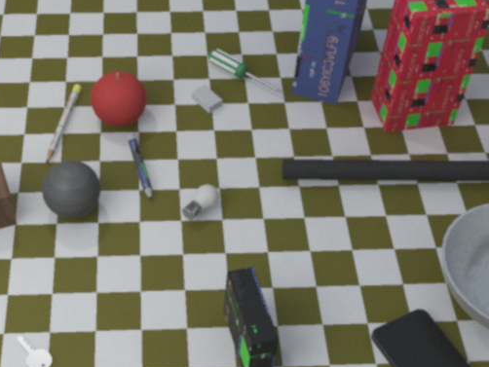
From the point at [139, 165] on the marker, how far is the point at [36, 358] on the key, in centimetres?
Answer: 27.6 centimetres
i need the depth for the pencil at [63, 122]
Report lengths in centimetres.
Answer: 111.4 centimetres
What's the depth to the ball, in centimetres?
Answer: 97.6 centimetres
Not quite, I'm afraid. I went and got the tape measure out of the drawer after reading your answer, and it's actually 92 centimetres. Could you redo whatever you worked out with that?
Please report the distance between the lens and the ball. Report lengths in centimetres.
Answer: 92 centimetres
